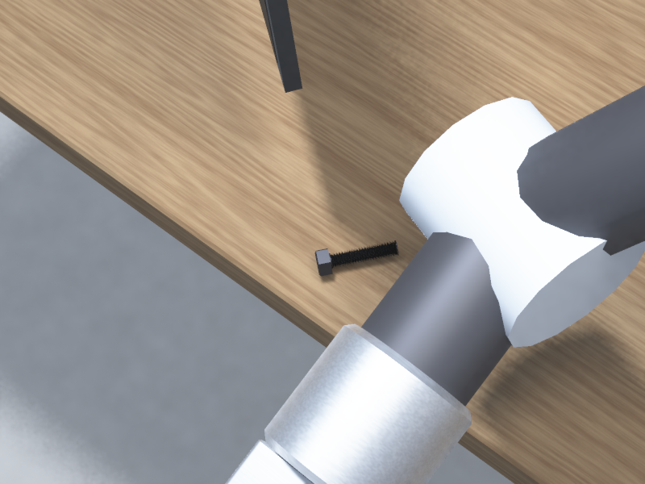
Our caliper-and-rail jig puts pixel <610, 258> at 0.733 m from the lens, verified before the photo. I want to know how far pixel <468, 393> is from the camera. 0.739 m.
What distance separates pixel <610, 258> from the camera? 0.733 m.
